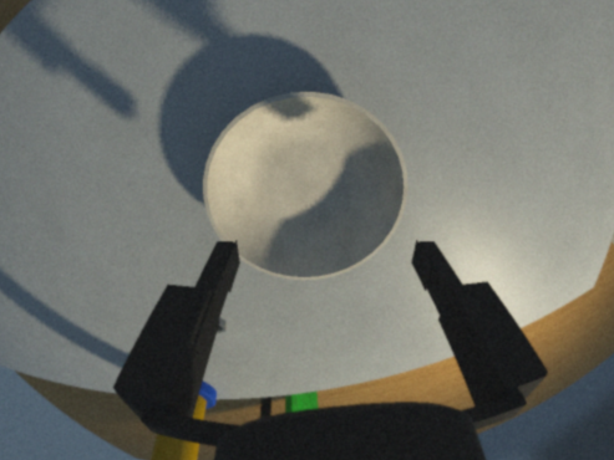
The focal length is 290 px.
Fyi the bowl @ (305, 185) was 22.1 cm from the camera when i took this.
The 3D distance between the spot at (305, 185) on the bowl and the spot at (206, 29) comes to 14.1 cm.
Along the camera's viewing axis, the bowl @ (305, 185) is 22.1 cm out.
